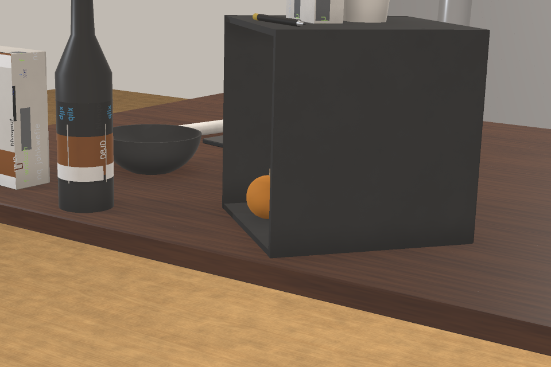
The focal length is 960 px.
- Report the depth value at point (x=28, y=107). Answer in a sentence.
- The camera is 55.2 in from point (x=28, y=107).
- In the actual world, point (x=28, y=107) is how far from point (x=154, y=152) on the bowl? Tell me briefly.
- Looks like 7.9 in.
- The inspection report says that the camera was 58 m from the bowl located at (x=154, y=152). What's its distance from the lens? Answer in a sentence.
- I think there's been a mix-up: it looks like 58 in, not 58 m.
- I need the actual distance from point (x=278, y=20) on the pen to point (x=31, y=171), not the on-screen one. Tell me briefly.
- Just about 19.5 in.
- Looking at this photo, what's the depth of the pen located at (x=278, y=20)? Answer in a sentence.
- The camera is 45.1 in from the pen located at (x=278, y=20).
